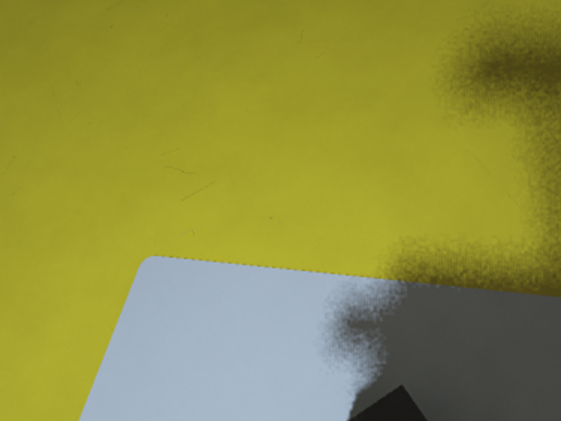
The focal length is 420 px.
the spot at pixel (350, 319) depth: 21.2 centimetres
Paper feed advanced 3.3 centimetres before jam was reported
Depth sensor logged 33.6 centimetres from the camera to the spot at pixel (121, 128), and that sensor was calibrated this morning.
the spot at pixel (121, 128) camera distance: 33.6 centimetres
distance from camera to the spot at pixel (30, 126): 35.9 centimetres
